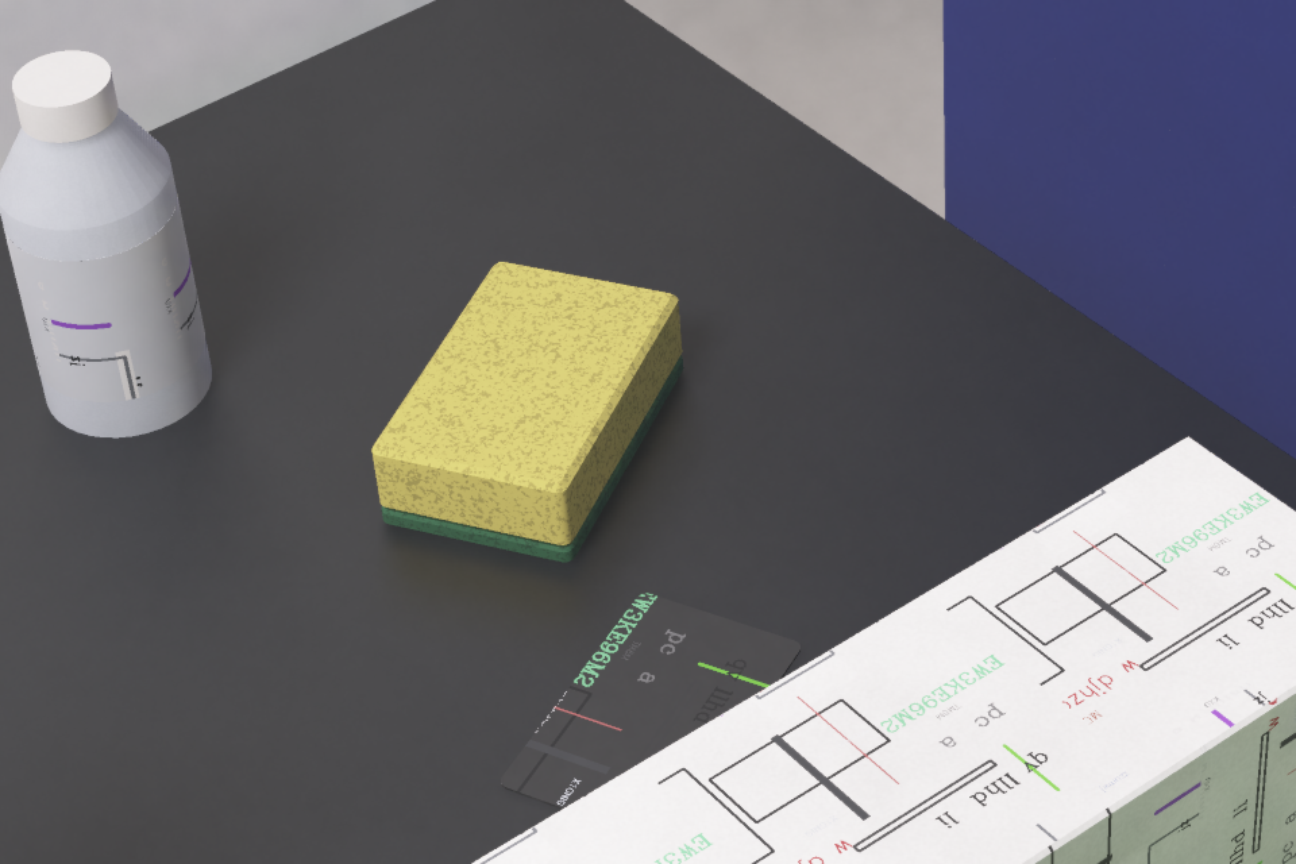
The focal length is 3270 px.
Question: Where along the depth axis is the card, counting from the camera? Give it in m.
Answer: Roughly 0.941 m.

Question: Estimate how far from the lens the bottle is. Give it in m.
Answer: Roughly 0.998 m.

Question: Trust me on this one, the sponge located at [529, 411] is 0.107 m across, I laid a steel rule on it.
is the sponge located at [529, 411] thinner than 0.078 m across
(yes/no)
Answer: No.

